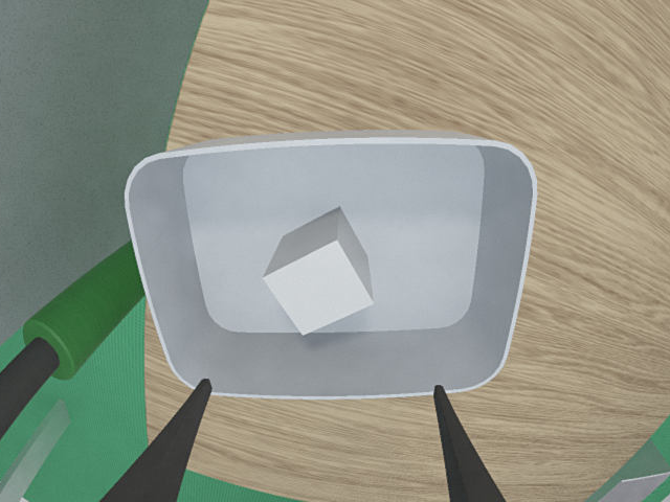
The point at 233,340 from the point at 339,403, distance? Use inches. 5
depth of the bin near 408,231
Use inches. 11
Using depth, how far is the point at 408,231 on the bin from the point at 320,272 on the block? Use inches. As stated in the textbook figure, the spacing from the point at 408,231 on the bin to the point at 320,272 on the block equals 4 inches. 4
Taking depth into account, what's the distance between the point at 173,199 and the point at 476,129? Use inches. 10
